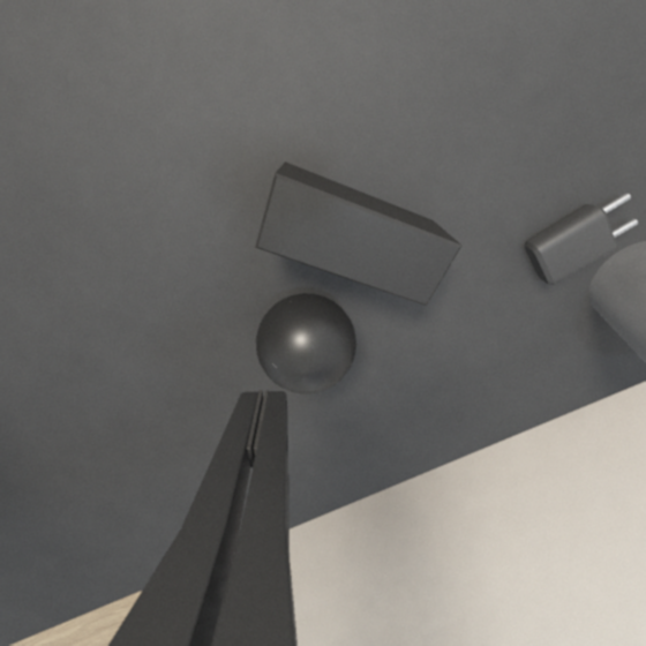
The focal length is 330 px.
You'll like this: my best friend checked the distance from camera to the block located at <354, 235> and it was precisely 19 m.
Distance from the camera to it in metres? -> Roughly 0.165 m. The 19 m figure must have the wrong number or unit.
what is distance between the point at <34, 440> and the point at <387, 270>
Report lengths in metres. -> About 0.37 m
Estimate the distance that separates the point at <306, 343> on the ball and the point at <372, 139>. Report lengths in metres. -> About 0.123 m
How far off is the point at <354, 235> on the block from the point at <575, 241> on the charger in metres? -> About 0.144 m
